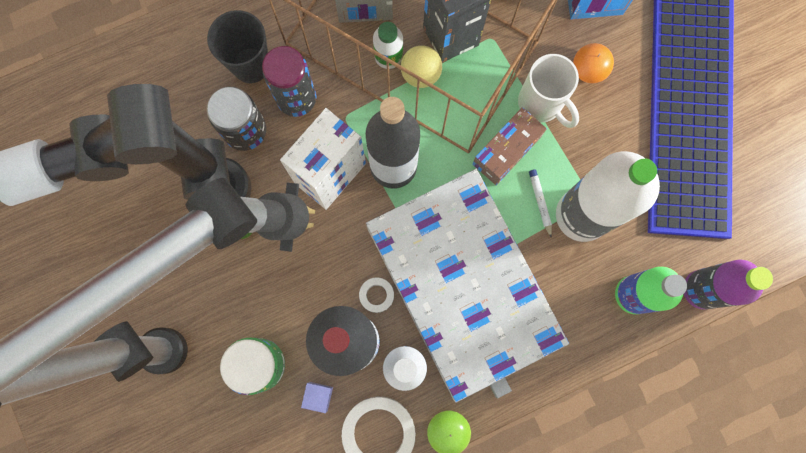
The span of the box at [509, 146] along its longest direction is 11.8 cm.
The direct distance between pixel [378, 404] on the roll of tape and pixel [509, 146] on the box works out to 44.5 cm.
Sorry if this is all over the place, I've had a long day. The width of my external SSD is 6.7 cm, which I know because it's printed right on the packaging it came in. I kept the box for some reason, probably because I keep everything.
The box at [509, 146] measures 5.5 cm across.
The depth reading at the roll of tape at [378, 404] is 115.8 cm.
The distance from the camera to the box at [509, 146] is 119.2 cm.
